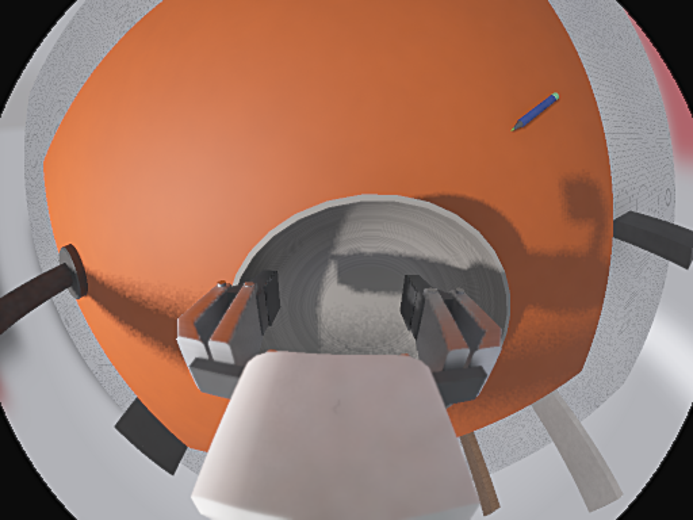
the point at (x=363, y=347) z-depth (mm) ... 194
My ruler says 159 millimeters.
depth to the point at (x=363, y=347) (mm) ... 159
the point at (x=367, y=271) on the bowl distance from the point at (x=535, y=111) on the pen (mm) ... 165
